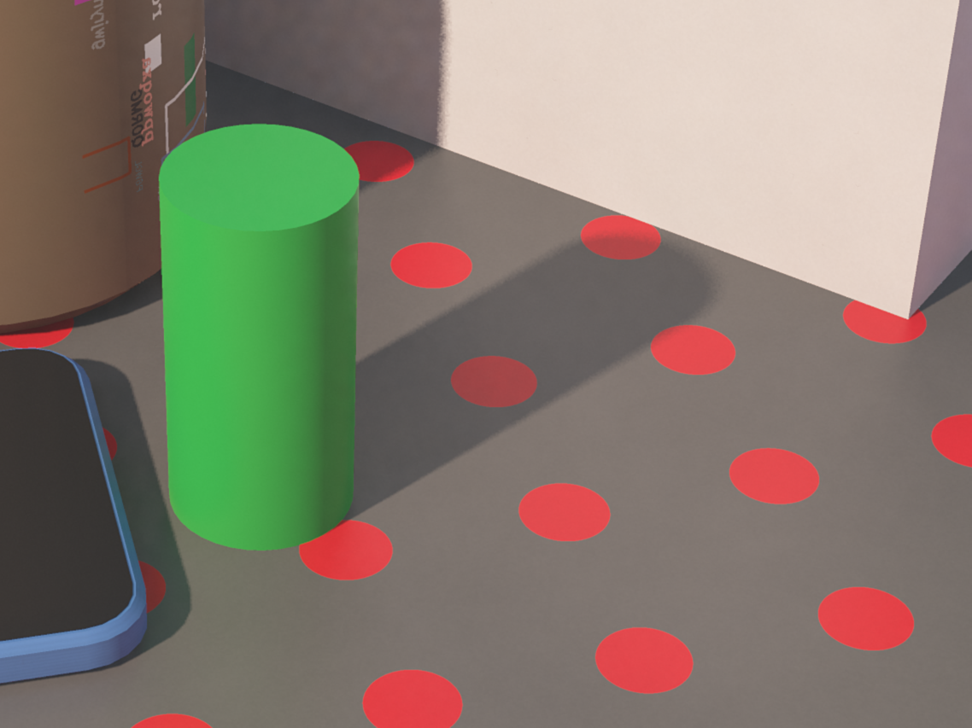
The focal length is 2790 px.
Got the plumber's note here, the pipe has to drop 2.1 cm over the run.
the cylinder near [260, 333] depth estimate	42.6 cm
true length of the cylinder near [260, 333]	6.9 cm
